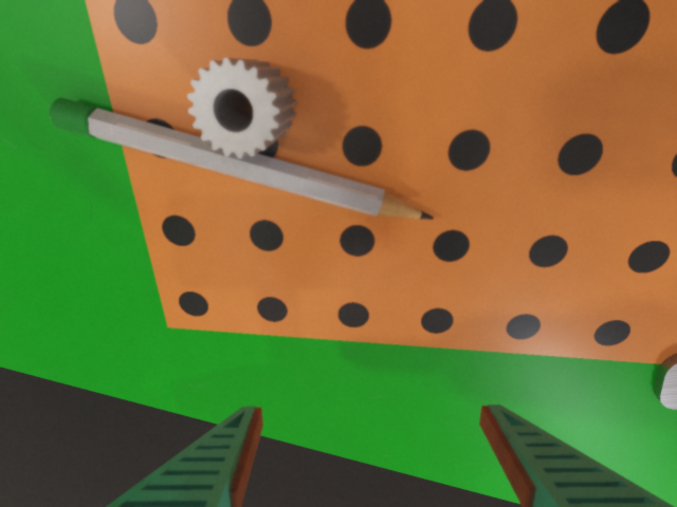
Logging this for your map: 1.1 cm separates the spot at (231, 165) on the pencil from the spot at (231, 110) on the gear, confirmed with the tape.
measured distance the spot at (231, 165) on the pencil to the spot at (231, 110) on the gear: 1.1 cm.
